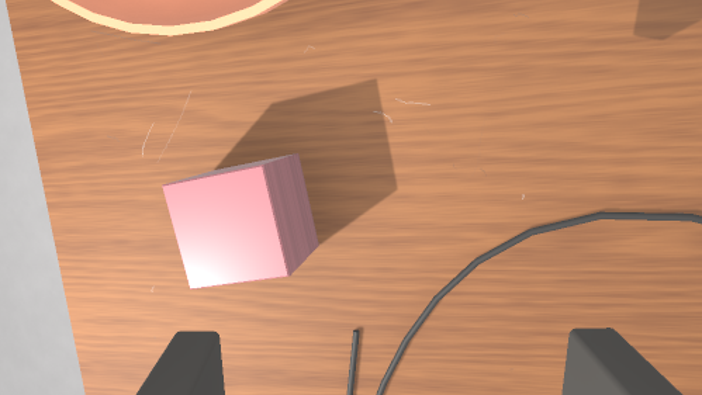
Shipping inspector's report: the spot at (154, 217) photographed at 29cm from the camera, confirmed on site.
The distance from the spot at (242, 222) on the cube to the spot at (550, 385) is 18cm.
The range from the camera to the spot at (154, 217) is 29cm.
